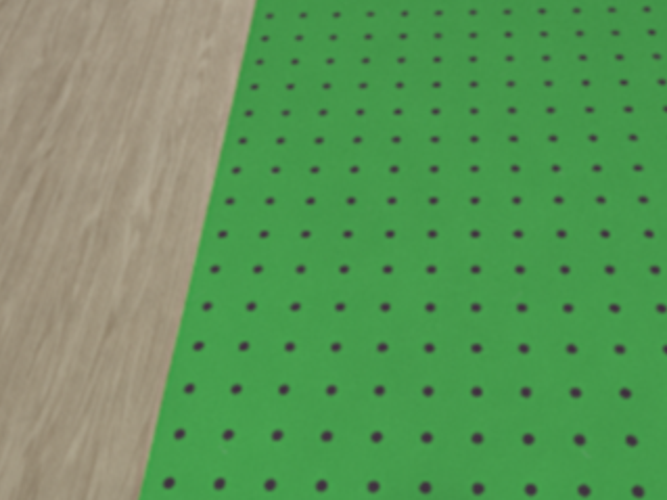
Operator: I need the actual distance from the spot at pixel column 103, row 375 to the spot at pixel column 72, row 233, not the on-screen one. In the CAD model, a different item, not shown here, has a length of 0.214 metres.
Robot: About 0.356 metres
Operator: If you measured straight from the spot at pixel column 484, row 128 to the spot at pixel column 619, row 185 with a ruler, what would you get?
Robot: About 0.101 metres
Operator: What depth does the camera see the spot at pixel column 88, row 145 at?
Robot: About 1.692 metres
